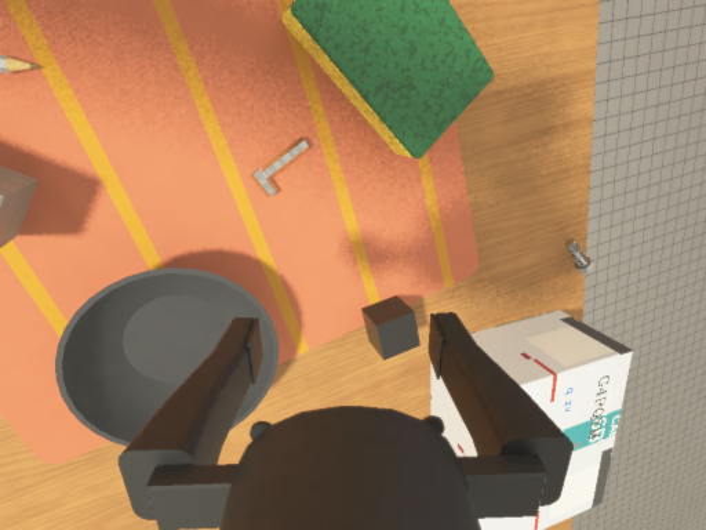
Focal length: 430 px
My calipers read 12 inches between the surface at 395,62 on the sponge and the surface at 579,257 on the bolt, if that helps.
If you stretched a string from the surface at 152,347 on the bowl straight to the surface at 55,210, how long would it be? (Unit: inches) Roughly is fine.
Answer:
5
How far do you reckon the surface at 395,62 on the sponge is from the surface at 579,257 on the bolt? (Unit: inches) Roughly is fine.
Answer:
12
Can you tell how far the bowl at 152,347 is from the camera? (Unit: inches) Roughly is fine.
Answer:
14
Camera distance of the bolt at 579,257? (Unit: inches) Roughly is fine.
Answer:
18
